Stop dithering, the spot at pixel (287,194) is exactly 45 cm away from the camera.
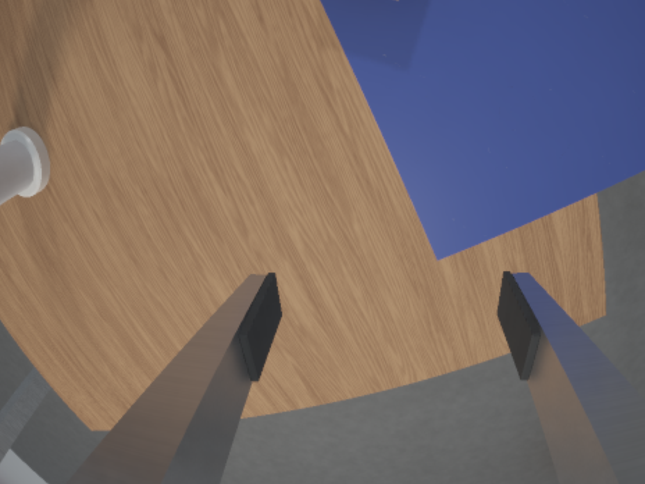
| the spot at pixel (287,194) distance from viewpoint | 45 cm |
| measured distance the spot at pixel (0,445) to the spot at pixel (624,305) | 248 cm |
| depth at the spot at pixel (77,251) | 52.8 cm |
